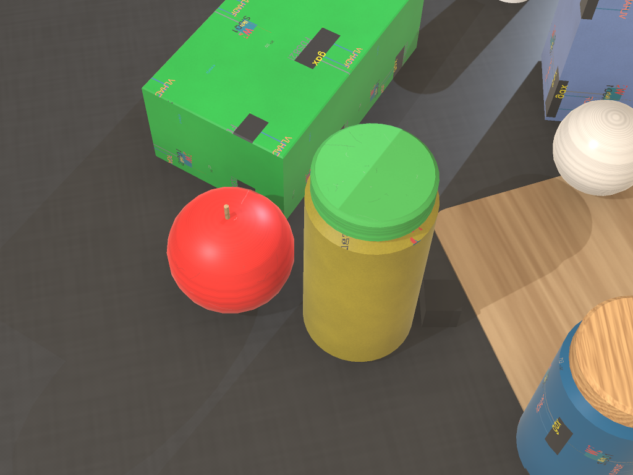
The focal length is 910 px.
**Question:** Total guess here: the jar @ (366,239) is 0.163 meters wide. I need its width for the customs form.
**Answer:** 0.059 meters

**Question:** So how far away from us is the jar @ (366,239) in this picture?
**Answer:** 0.389 meters

